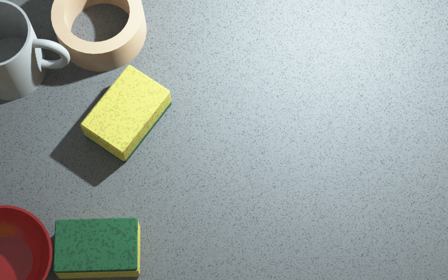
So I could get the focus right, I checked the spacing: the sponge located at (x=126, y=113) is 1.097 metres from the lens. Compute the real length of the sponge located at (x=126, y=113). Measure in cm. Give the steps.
Depth = 109.7 cm (given)
Endpoints: (100, 147), (152, 80)
Size in pixels = sqrt((152 - 100)^2 + (147 - 80)^2) = 85 px
Focal length ≈ 970 px
Actual size = depth * size in pixels / focal length = 109.7 * 85 / 970 = 9.6 cm
